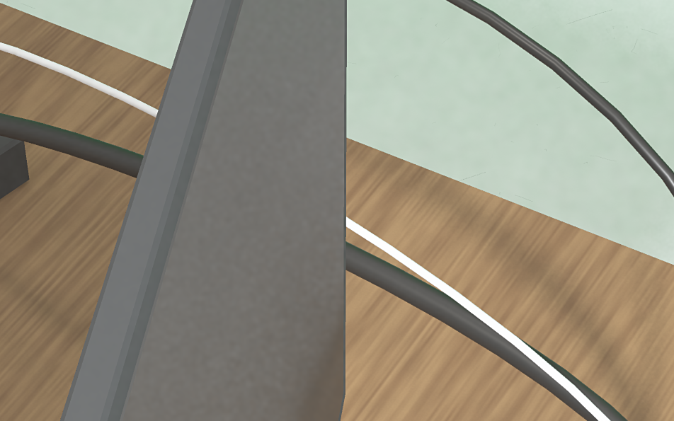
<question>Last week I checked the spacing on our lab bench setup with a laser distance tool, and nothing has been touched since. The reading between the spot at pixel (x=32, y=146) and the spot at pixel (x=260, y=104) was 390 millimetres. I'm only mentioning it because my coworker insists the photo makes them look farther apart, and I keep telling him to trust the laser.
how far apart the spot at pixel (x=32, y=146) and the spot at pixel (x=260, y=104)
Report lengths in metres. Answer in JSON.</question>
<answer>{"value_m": 0.39}</answer>
